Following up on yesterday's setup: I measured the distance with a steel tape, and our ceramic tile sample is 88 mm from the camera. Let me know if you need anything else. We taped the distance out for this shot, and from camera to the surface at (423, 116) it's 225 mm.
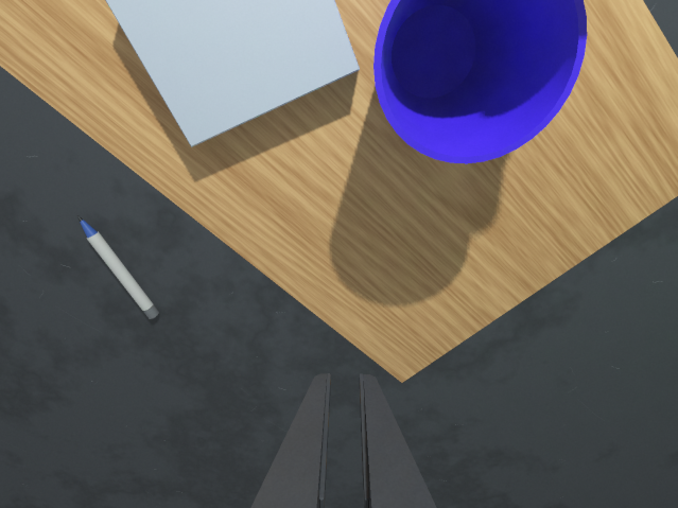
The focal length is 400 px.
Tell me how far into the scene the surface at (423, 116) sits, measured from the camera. 225 mm
